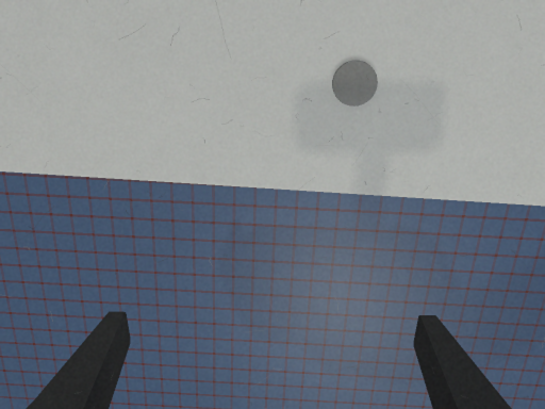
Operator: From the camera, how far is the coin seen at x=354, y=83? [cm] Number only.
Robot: 23.5
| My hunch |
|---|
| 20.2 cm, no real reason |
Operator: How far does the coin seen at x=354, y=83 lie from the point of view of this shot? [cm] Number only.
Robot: 23.5
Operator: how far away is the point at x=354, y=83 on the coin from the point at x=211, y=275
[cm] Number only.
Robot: 13
